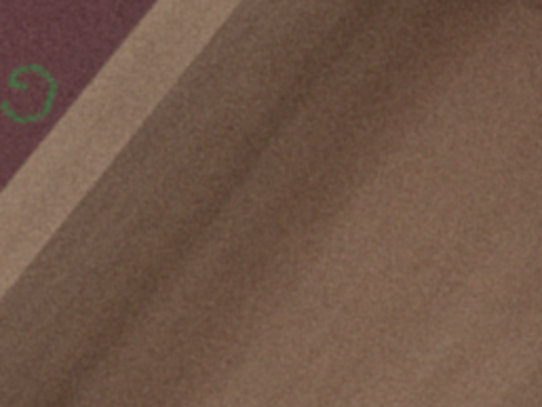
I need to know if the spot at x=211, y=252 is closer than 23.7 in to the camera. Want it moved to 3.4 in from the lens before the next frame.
yes
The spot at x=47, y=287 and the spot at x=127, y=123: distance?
The spot at x=47, y=287 and the spot at x=127, y=123 are 0.7 in apart.
